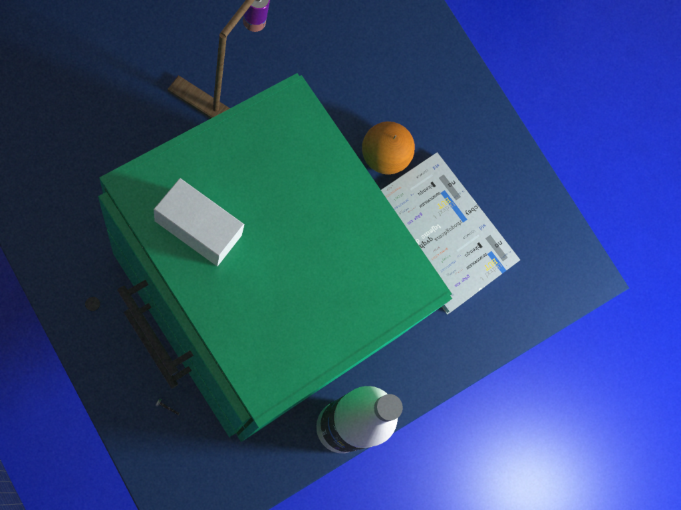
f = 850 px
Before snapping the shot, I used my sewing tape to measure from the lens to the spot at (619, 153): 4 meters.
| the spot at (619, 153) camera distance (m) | 4 |
